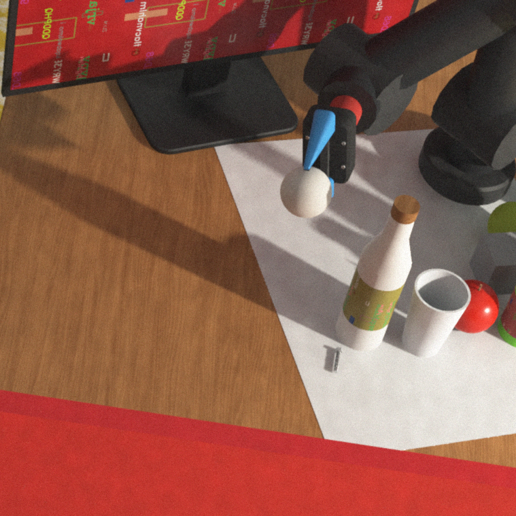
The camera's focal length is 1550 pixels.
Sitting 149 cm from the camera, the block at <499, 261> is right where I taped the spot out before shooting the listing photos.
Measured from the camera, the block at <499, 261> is 149 cm away.
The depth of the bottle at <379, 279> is 137 cm.
